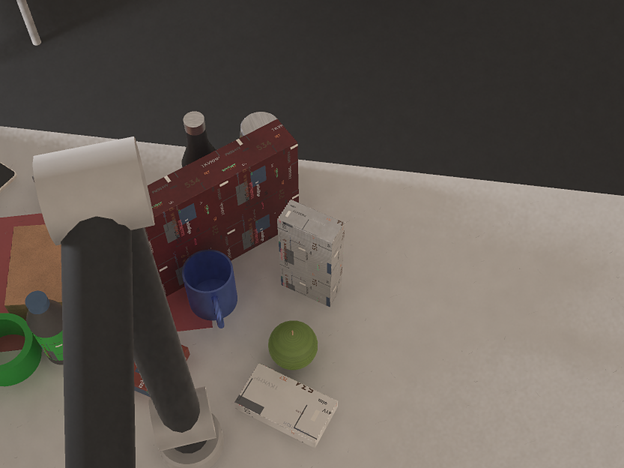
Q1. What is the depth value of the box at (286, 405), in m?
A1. 1.2 metres

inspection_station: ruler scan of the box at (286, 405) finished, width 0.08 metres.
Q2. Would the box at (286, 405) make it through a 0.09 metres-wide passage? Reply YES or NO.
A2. YES

